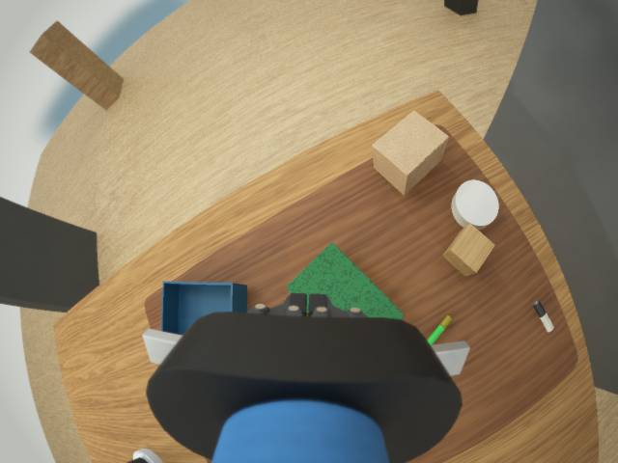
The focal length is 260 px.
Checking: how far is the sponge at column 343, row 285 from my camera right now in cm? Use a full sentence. Seen from the camera, the sponge at column 343, row 285 lies at a depth of 25.9 cm.
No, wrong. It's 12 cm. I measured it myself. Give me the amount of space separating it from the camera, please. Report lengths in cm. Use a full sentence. The camera is separated from the sponge at column 343, row 285 by 12 cm.
